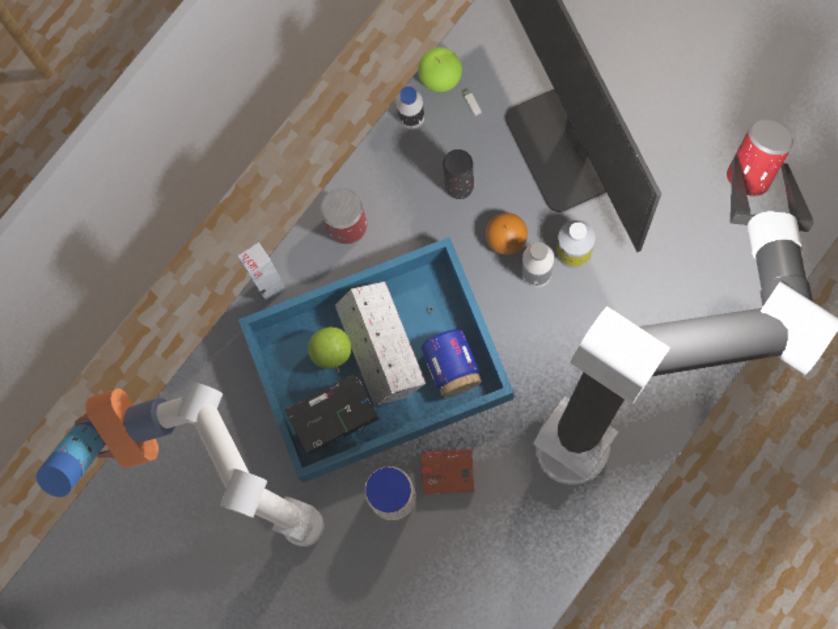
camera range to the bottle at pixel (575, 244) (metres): 2.62
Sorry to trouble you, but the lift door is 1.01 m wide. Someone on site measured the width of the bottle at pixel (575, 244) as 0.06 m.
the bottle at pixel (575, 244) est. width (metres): 0.06
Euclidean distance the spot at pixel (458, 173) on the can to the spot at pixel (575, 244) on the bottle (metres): 0.24
